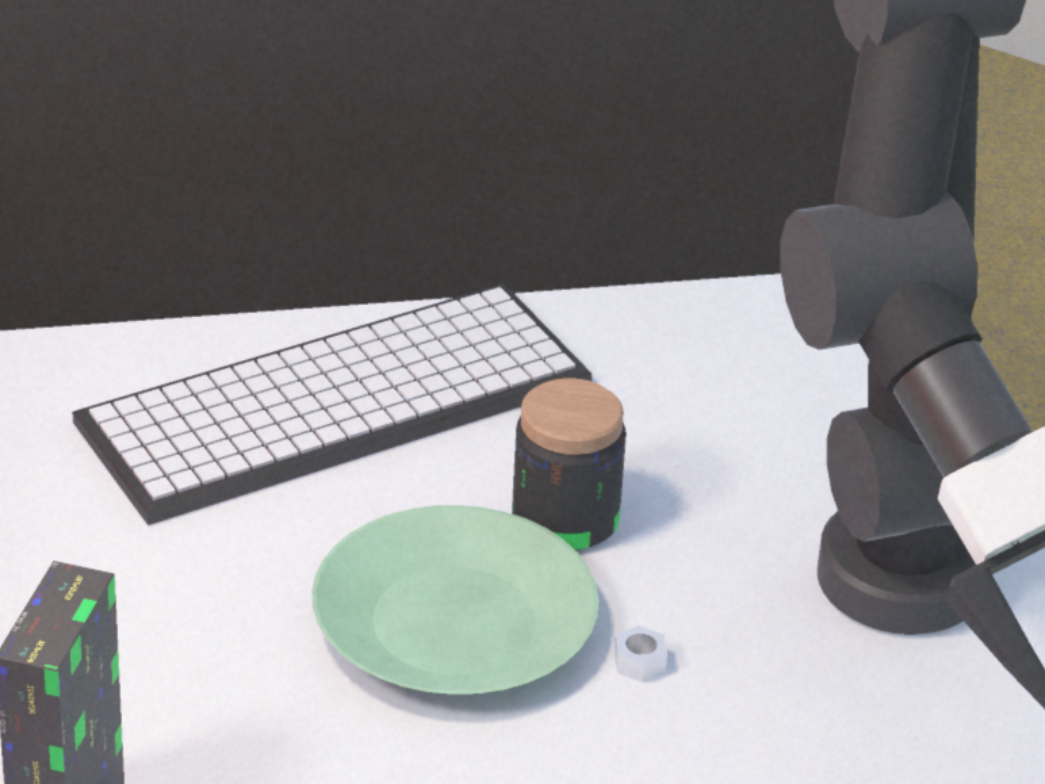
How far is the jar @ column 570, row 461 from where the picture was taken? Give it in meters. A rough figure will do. ~2m
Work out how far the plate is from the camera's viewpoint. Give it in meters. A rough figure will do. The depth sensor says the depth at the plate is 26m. 26m can't be right. It looks like about 2m.
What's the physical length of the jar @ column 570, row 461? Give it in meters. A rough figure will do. ~0.1m
